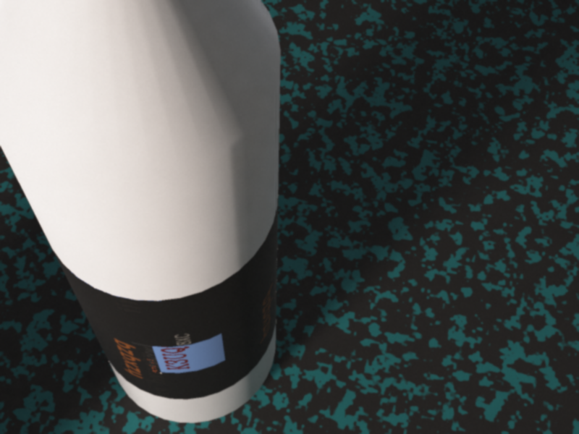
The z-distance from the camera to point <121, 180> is 219 millimeters.
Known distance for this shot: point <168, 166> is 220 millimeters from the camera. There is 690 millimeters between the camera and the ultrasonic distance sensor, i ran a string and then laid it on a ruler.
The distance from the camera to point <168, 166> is 220 millimeters.
